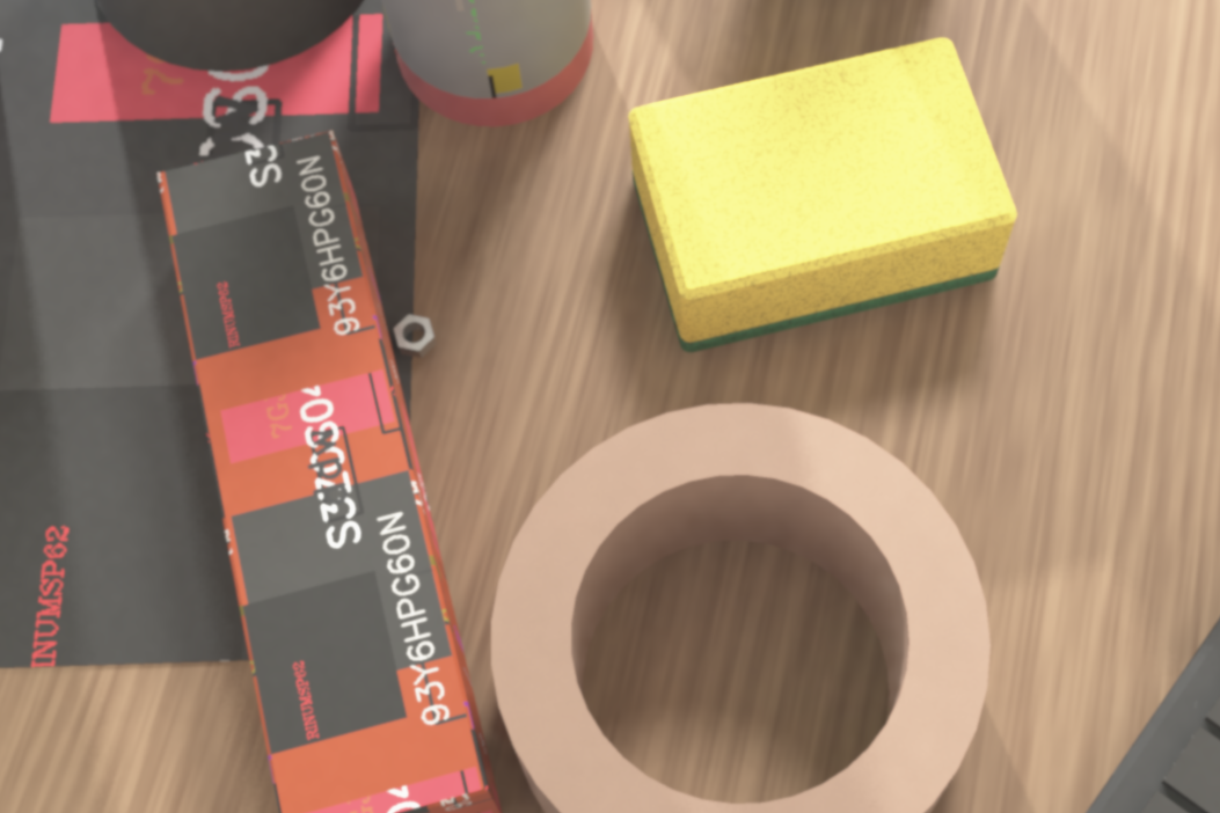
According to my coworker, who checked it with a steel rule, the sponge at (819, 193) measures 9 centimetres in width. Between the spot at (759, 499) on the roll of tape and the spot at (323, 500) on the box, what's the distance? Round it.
10 centimetres

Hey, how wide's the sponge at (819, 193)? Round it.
9 centimetres

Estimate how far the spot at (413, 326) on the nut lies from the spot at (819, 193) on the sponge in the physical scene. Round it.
11 centimetres

